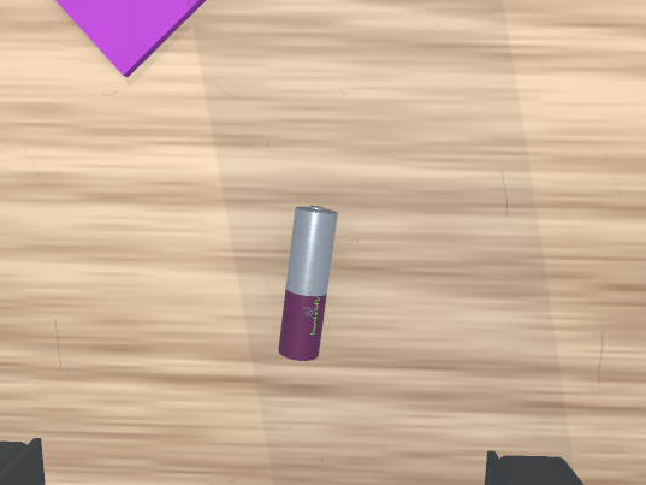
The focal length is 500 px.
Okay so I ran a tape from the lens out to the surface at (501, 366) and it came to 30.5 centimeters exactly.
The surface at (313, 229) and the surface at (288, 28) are 11 centimeters apart.
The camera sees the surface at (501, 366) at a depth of 30.5 centimeters.
